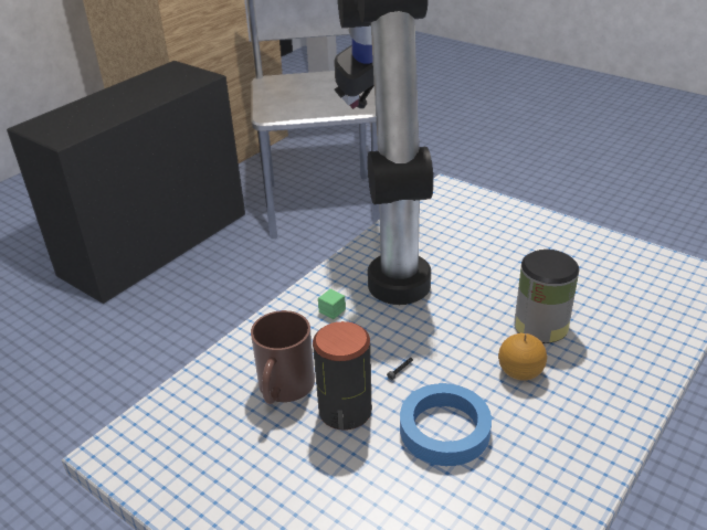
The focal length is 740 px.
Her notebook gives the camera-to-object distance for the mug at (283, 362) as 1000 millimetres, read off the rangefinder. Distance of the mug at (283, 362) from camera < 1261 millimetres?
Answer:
Yes.
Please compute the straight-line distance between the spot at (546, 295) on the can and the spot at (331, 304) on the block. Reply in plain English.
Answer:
327 millimetres
